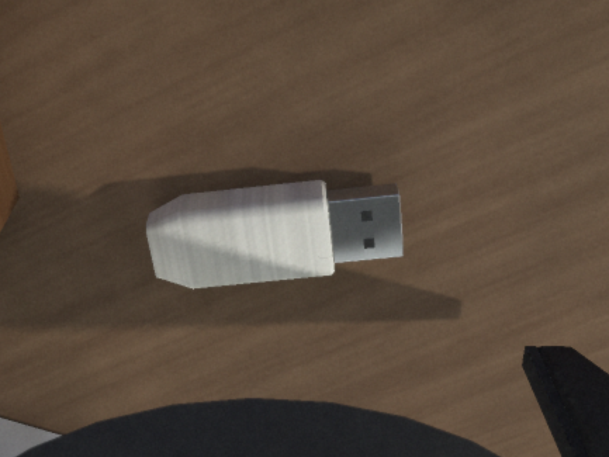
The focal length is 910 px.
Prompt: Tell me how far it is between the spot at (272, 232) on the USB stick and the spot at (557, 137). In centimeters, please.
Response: ~5 cm

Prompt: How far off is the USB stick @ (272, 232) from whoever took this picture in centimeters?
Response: It's about 15.1 cm away.

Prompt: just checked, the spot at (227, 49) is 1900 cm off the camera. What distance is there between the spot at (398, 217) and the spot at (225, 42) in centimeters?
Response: ~4 cm

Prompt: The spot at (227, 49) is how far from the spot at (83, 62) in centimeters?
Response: About 2.3 cm, straight-line.

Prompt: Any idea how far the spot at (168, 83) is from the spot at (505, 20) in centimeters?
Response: Around 5.4 cm, point to point.

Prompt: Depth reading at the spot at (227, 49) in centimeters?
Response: About 14.5 cm, going by the photo. Is 1900 cm a typo?

